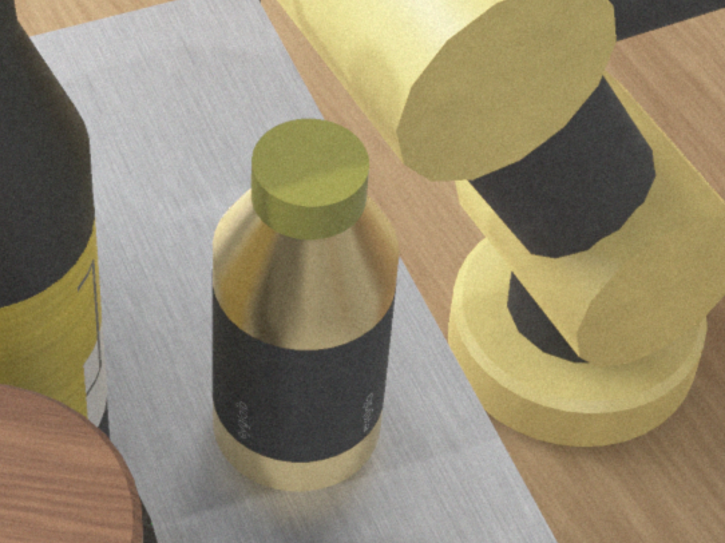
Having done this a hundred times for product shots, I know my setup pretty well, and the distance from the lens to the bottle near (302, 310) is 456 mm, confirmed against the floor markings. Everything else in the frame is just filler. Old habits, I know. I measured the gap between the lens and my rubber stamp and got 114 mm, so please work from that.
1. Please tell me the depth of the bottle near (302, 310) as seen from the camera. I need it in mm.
The distance between the lens and the bottle near (302, 310) is 456 mm.
